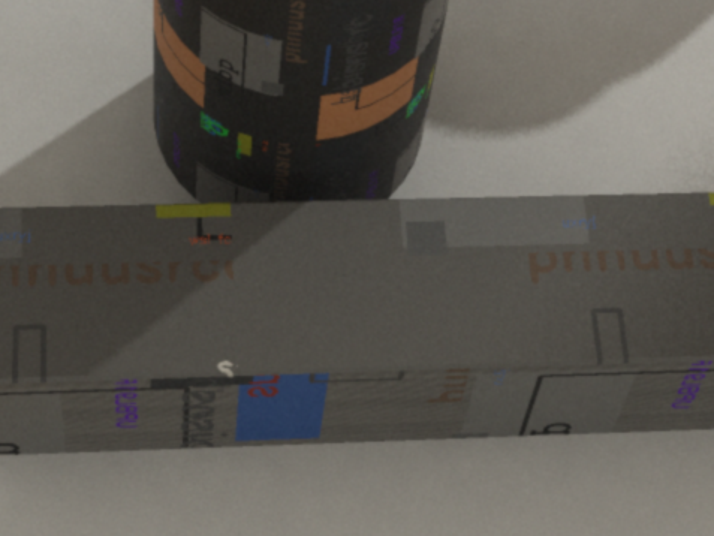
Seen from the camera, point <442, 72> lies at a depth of 56.3 cm.
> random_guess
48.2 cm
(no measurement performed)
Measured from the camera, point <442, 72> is 56.3 cm away.
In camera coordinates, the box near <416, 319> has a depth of 48.8 cm.
